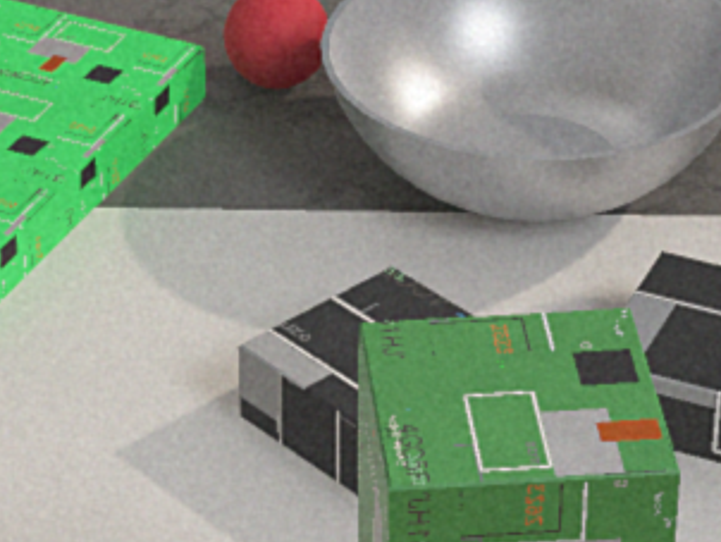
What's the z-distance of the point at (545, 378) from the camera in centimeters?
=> about 75.5 cm
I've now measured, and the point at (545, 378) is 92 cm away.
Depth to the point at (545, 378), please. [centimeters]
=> 92 cm
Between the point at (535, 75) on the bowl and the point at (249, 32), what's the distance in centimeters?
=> about 14 cm
